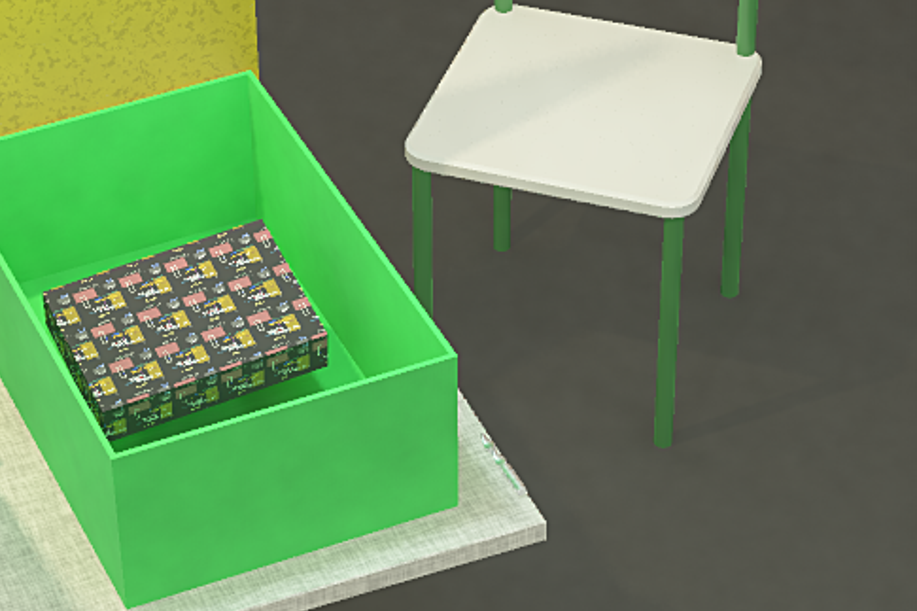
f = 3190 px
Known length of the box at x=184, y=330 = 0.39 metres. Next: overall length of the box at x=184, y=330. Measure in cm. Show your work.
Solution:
True span ≈ 39.0 cm (from the question)
So the length is 39.0 cm.
